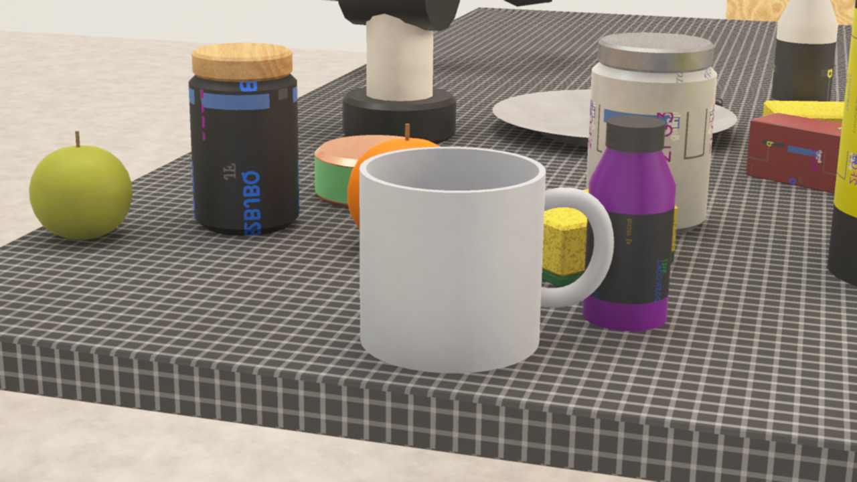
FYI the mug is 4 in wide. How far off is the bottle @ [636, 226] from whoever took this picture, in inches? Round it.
21 in
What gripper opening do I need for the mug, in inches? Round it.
4 in
